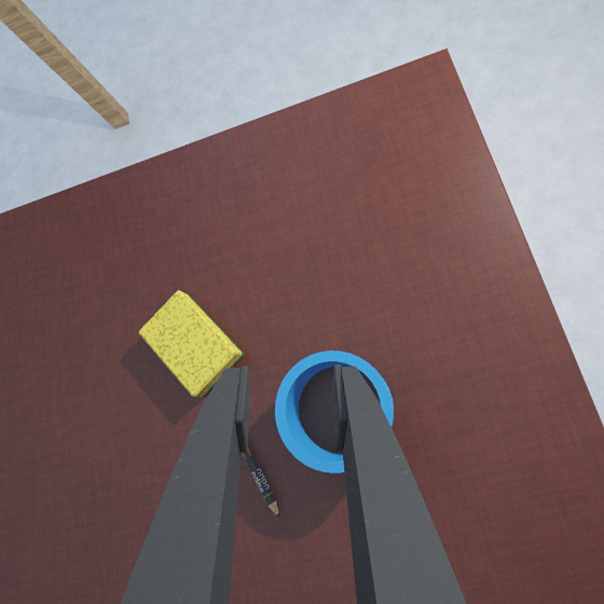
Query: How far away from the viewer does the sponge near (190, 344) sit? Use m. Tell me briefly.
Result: Around 0.406 meters.
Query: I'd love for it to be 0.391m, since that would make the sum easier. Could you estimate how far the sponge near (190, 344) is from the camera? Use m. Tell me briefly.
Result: 0.406 meters.
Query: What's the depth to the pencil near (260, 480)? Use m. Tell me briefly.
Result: 0.381 meters from the camera.
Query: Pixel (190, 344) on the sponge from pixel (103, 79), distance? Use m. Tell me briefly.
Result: Somewhere around 1.844 meters.
